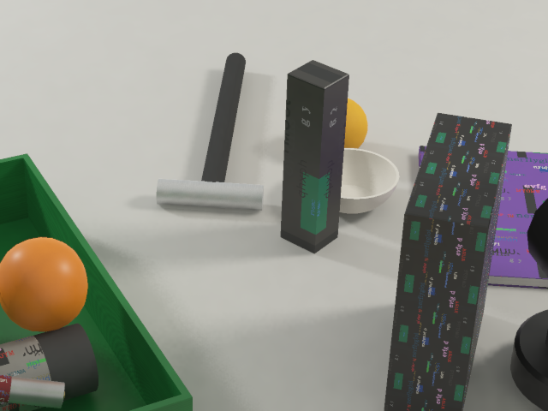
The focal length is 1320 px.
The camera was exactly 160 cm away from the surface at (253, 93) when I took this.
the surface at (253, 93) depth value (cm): 160
